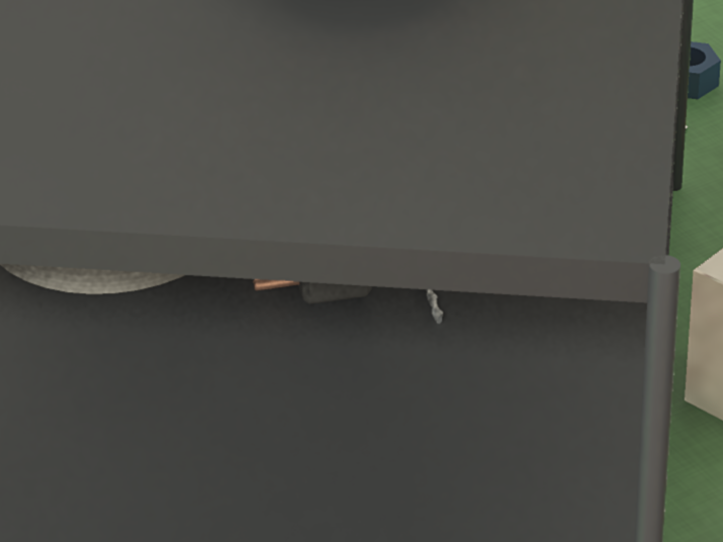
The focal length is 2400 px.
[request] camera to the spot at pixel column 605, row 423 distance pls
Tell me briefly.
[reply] Somewhere near 85.2 centimetres.
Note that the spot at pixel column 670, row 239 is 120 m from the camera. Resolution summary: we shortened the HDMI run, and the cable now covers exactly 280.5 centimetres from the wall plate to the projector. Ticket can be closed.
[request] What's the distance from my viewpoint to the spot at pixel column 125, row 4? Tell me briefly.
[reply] About 81.2 centimetres.
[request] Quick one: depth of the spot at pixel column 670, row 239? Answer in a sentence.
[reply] That 120 m doesn't fit this picture. I'd estimate 120.9 centimetres.
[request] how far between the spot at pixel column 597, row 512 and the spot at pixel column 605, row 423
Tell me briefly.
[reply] Straight line: 4.7 centimetres.
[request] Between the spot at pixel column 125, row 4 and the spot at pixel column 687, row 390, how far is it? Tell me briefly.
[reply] Close to 39.7 centimetres.
